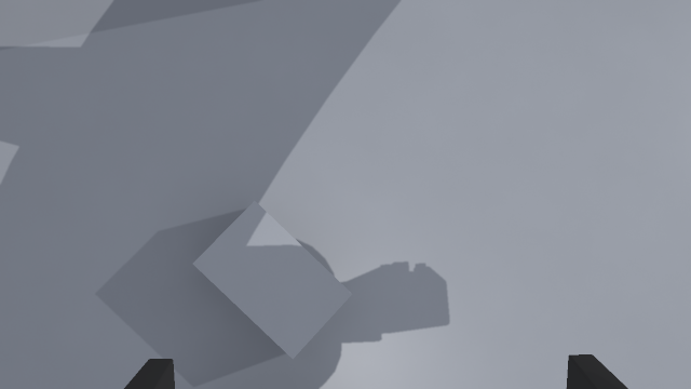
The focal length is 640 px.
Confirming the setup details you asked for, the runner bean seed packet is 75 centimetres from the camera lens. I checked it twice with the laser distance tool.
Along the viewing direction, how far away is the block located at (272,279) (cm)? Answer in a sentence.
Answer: It's roughly 29.2 centimetres from the lens.
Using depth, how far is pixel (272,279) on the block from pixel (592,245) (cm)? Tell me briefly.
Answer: approx 17.2 centimetres
